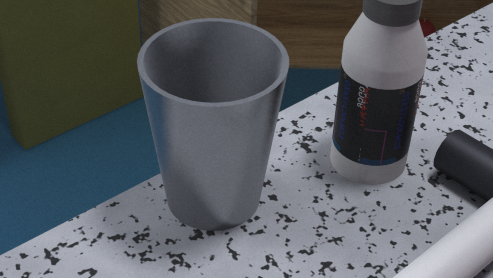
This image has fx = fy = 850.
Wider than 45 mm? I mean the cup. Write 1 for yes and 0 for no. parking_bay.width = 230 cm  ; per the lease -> 1
